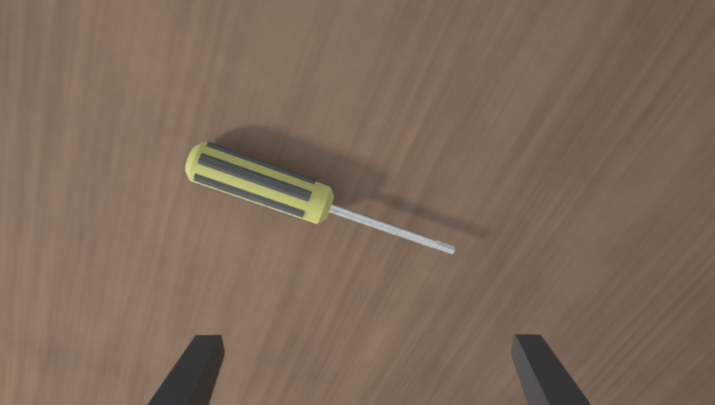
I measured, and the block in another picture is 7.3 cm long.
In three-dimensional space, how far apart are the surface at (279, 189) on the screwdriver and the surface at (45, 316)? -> 16.5 cm
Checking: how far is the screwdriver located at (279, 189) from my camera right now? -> 18.1 cm
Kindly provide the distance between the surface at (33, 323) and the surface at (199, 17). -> 19.7 cm
